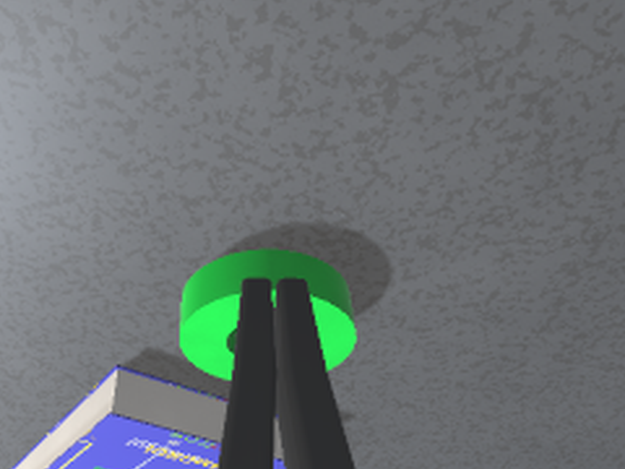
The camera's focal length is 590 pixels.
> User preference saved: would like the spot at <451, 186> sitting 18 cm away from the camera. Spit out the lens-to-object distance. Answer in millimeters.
205 mm
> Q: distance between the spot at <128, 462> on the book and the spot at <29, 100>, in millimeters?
214 mm
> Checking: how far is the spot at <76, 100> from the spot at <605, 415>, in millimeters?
316 mm
